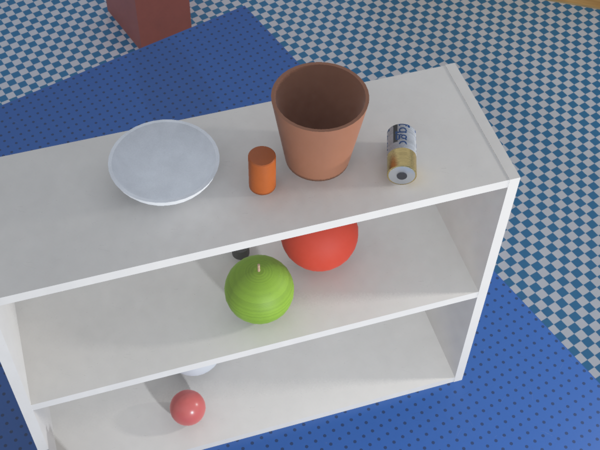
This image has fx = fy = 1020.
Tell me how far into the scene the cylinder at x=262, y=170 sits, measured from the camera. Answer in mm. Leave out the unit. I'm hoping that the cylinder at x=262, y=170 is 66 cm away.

861

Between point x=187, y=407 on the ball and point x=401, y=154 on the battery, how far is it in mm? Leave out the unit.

405

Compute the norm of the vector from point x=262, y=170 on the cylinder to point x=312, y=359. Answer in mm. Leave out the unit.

394

